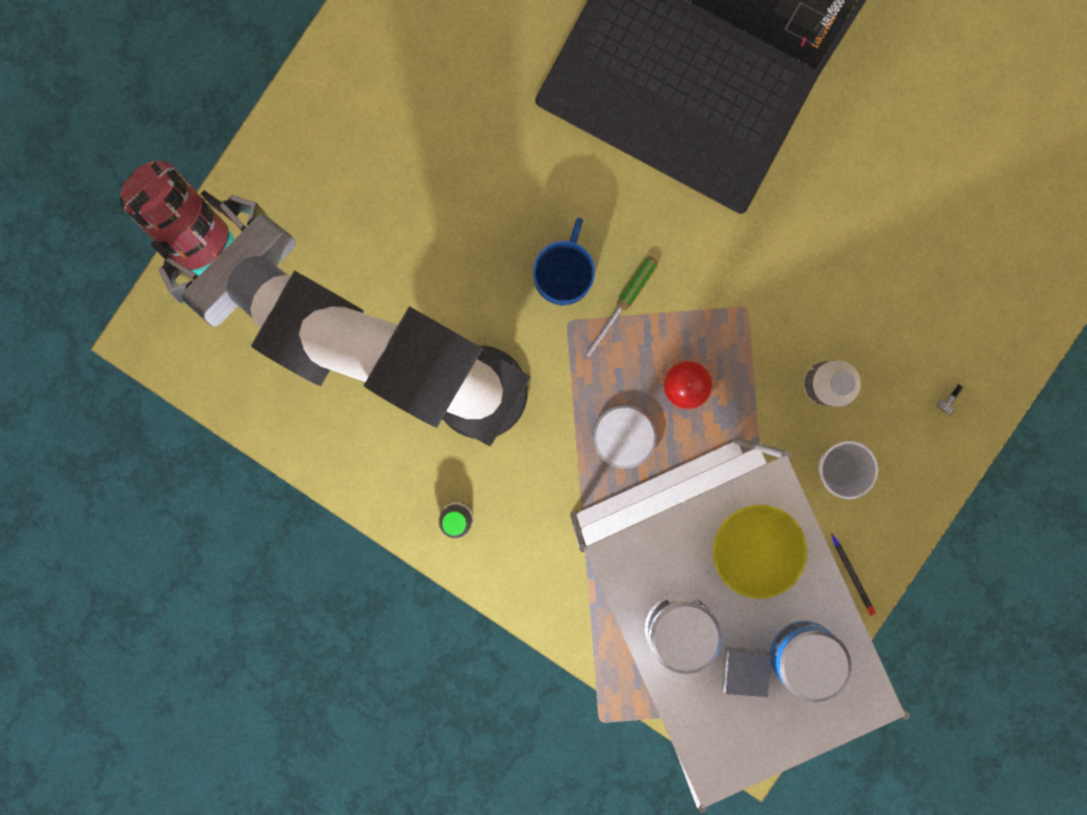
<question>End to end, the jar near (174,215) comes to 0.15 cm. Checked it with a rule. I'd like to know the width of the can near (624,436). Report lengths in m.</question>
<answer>0.08 m.</answer>
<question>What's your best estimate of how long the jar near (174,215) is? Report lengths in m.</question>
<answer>It looks closer to 0.15 m, so I'd double-check that 0.15 cm.</answer>
